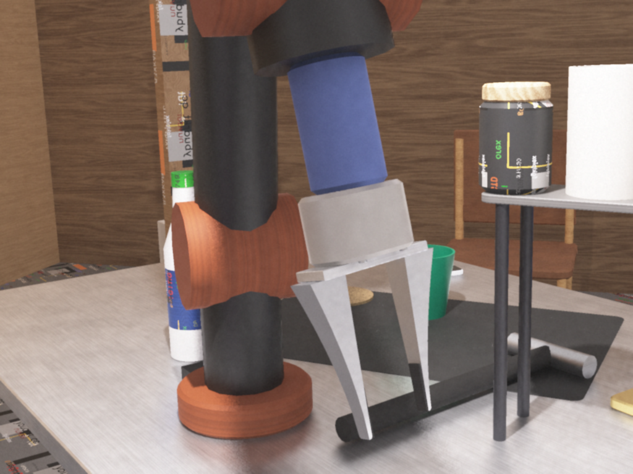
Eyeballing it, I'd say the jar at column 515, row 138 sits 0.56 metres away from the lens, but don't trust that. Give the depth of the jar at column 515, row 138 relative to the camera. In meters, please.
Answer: 0.77 metres
